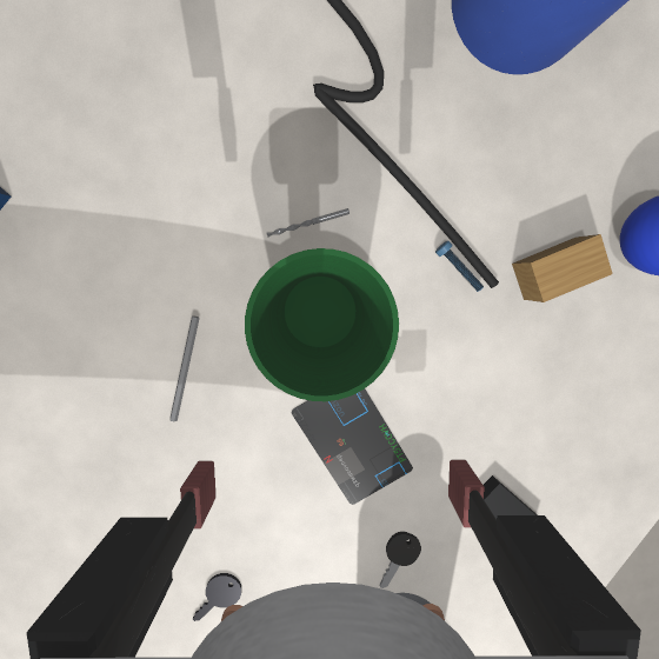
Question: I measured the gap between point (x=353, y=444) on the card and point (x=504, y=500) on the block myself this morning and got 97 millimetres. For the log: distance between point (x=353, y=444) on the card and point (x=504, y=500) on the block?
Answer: 97 millimetres

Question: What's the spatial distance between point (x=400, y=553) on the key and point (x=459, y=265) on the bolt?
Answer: 182 millimetres

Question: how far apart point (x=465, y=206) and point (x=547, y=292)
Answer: 65 millimetres

